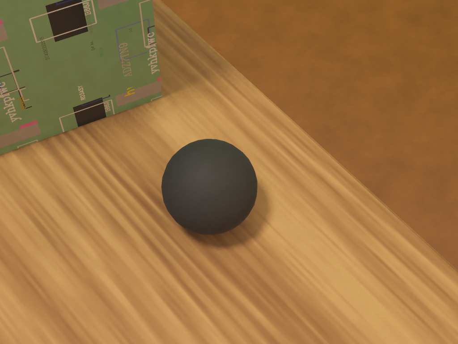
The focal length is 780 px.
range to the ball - 337 millimetres
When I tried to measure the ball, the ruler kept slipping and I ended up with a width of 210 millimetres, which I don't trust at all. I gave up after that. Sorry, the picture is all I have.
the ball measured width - 43 millimetres
